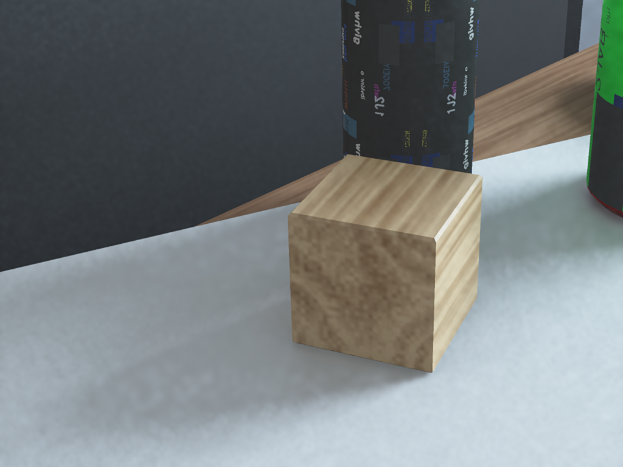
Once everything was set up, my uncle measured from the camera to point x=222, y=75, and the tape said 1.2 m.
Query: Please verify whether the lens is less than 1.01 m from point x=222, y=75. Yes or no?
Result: No
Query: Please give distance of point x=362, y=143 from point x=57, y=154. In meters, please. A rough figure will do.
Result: 0.55 m
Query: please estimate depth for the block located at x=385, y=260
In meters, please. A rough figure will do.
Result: 0.48 m
